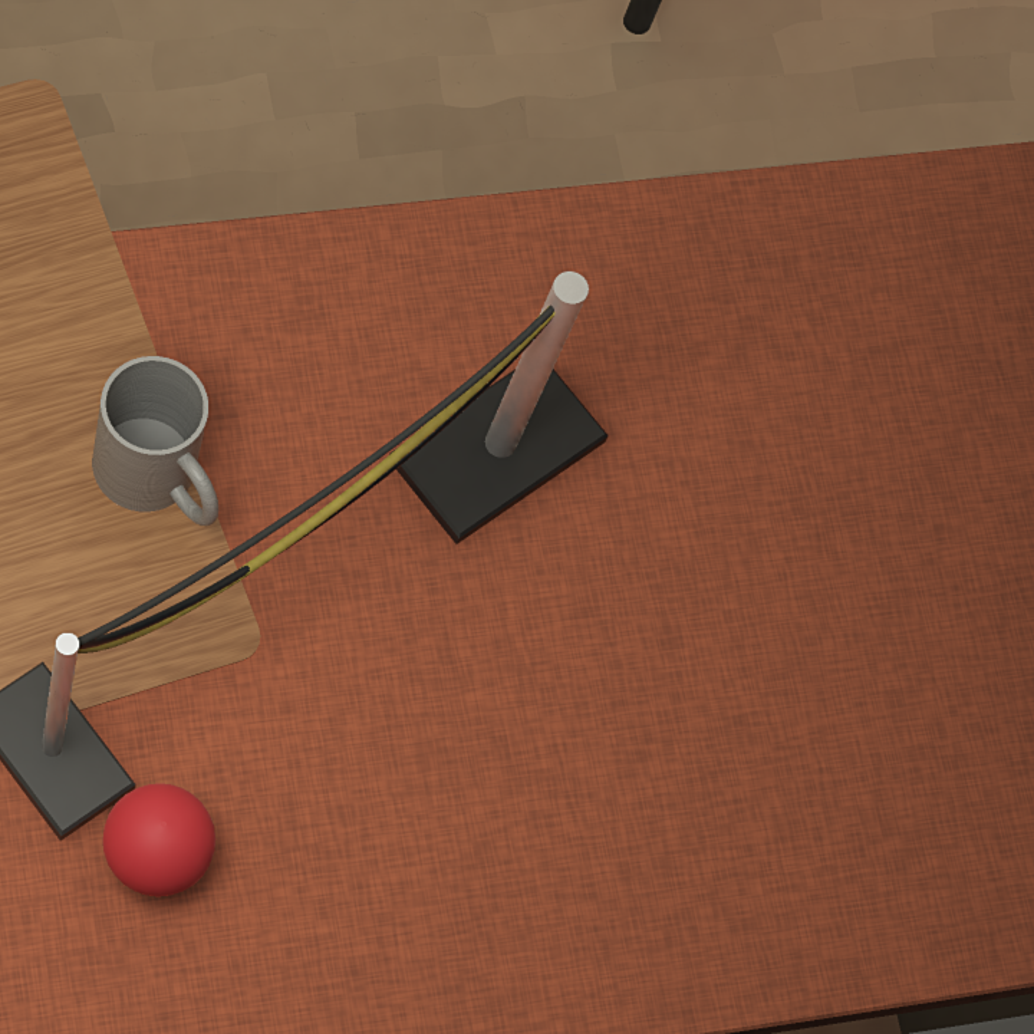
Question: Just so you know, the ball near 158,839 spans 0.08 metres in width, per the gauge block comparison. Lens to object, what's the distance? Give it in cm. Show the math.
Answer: Real size ≈ 8.0 cm, as given
Edges: (119, 879), (199, 800)
Size in the image = √((199 − 119)² + (879 − 800)²) = 112 px
Focal length ≈ 3110 px
Depth = focal length × real size ÷ size in the image = 3110 × 8.0 ÷ 112 = 222.1 cm
